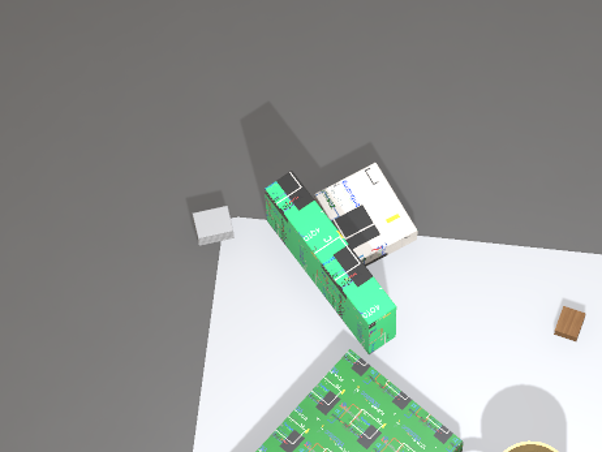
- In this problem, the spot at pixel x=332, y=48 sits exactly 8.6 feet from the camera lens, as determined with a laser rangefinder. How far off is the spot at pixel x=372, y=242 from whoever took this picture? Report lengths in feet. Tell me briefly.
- Along the camera's viewing axis, the spot at pixel x=372, y=242 is 8.3 feet out.
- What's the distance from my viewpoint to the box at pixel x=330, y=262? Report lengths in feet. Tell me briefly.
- The camera sees the box at pixel x=330, y=262 at a depth of 8.1 feet.
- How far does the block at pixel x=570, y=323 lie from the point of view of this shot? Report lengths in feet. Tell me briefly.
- The z-distance from the camera to the block at pixel x=570, y=323 is 8.3 feet.
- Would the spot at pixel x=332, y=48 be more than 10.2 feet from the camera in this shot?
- No.
